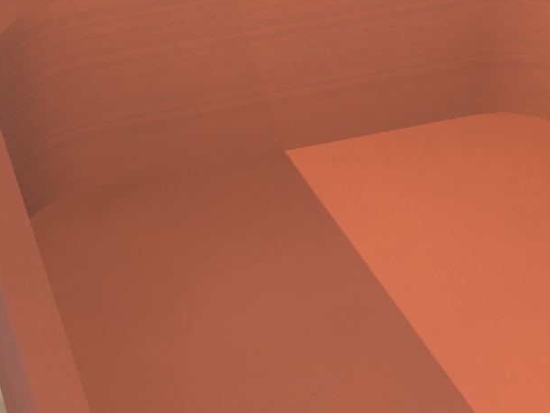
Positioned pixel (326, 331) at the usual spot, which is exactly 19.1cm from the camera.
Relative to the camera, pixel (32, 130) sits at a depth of 19.7cm.
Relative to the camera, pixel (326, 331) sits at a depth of 19.1cm.
